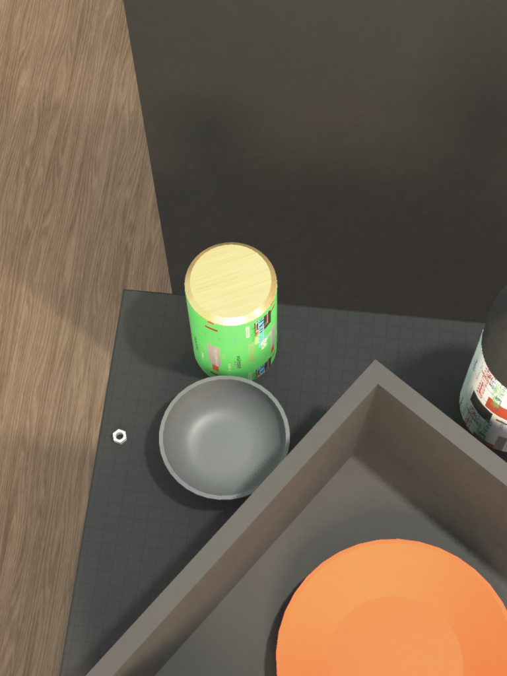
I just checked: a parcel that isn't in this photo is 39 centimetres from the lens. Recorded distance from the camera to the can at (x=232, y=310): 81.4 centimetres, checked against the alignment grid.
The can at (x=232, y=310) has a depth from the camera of 81.4 centimetres.
